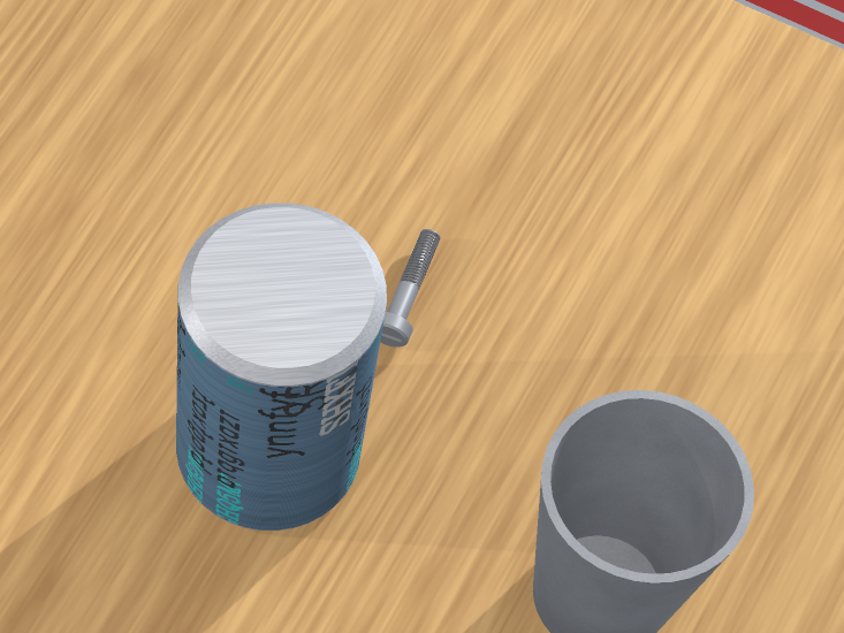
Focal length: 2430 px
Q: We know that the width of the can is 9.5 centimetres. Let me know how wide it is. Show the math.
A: Real size ~ 9.5 cm (as stated)
So the width is 9.5 cm.
